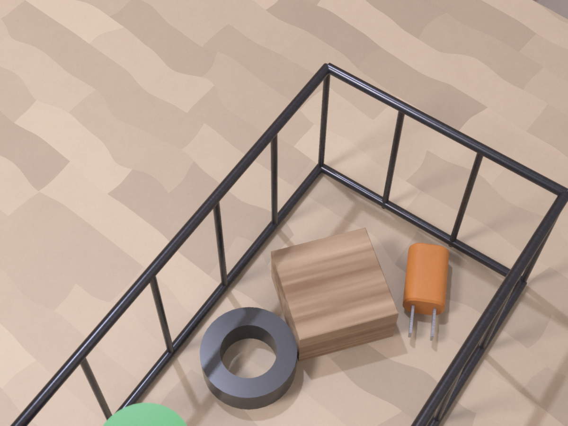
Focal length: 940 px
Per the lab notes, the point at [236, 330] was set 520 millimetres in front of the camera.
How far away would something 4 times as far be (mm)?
2080
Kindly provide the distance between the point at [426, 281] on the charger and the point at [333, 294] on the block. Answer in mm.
57
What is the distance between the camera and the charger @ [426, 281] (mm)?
533
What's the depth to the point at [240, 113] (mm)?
616
